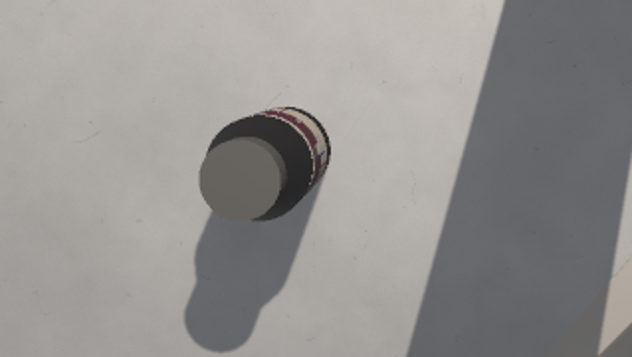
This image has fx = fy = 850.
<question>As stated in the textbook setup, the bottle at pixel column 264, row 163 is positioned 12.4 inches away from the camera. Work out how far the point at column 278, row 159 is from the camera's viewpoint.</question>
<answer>12.6 inches</answer>
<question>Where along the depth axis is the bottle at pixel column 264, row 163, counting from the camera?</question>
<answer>12.4 inches</answer>
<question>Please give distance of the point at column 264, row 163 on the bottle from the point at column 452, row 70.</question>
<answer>5 inches</answer>
